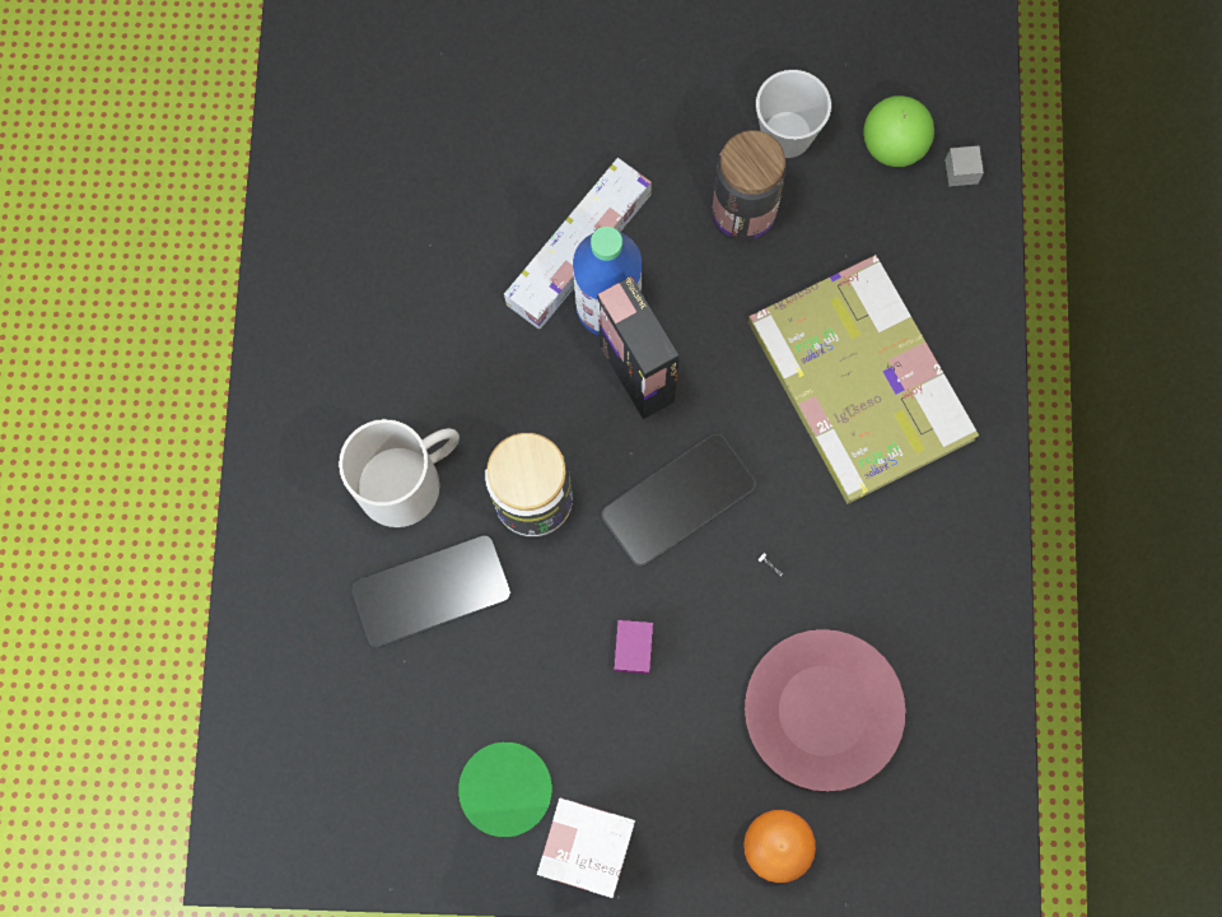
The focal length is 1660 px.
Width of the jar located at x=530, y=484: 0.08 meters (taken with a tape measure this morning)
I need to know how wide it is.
0.08 meters
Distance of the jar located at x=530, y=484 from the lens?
around 1.66 meters
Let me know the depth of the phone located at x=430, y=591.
around 1.77 meters
